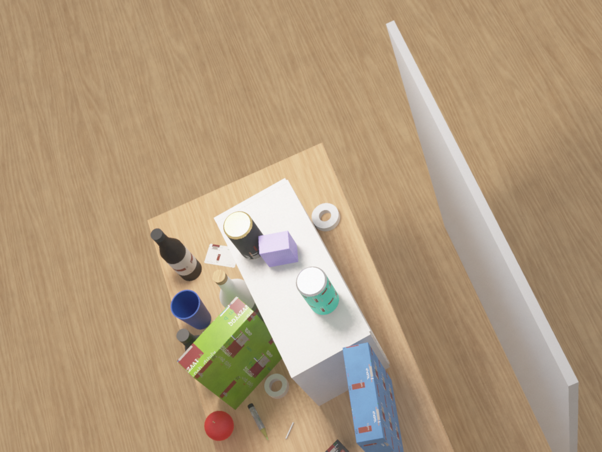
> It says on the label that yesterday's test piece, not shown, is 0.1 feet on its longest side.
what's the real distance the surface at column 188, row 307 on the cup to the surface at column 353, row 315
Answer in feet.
Estimated: 1.7 feet.
